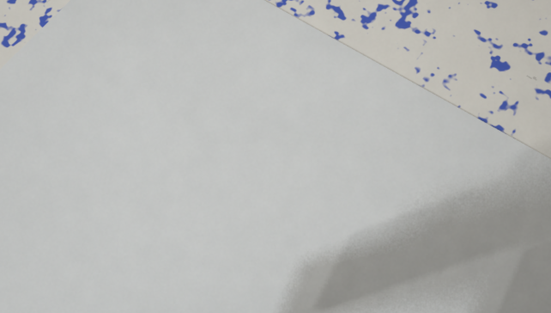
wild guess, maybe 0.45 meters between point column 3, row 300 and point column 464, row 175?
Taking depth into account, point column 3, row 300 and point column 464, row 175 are 0.19 meters apart.
